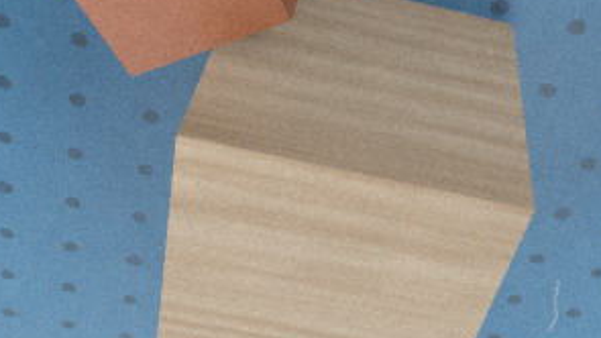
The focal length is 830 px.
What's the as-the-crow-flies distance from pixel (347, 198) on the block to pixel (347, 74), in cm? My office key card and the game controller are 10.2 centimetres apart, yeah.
2.3 centimetres

